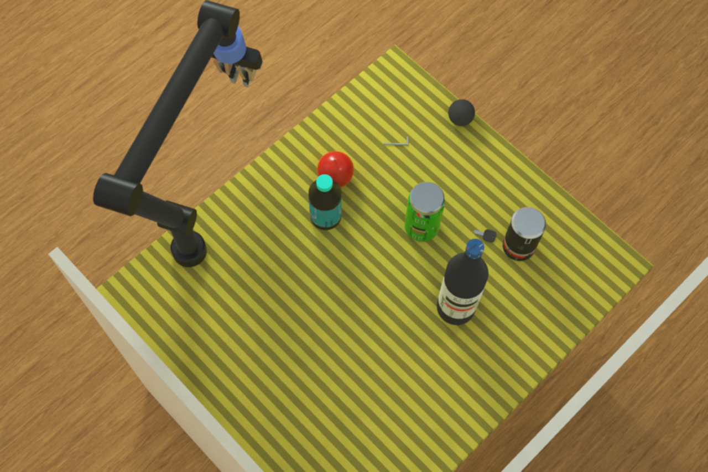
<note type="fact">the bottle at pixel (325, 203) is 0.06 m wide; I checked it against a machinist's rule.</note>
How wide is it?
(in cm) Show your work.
Physical span ≈ 6.0 cm, as given
So the width is 6.0 cm.
